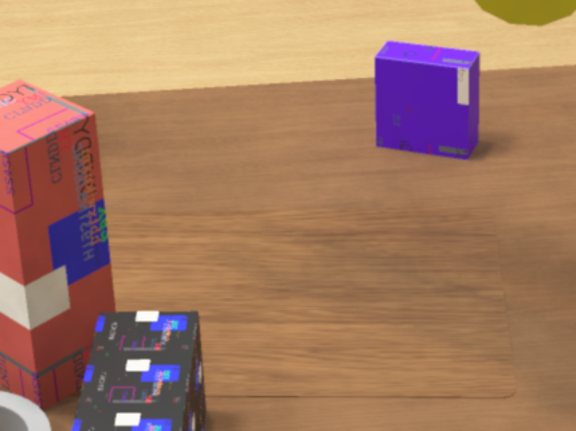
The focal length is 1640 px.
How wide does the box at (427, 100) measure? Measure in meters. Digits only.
0.08
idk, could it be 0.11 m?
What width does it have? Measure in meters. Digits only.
0.08
